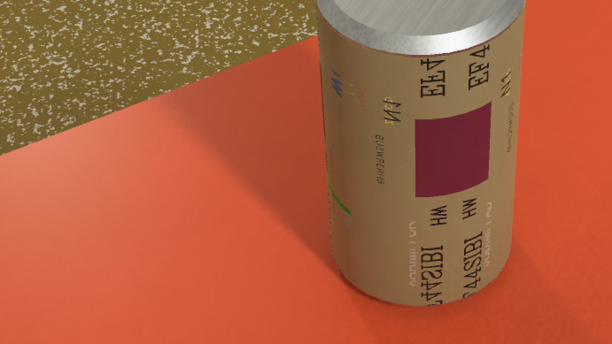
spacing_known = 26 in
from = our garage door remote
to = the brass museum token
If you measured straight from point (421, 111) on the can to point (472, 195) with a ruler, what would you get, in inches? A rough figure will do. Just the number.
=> 2
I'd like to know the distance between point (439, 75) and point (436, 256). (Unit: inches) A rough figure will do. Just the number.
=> 3
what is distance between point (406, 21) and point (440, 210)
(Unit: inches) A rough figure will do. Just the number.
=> 3
